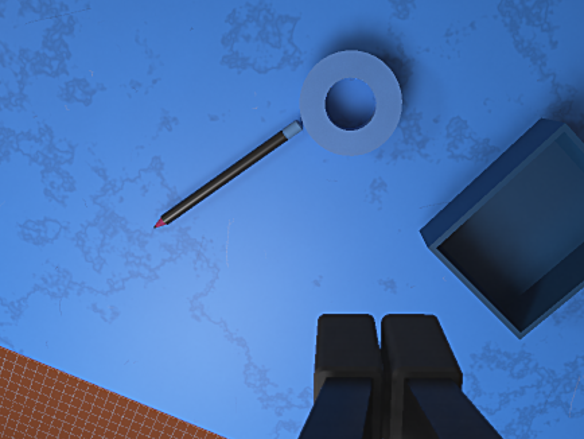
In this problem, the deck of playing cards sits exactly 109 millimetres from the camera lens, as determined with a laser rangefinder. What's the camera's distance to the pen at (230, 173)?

Approximately 371 millimetres.

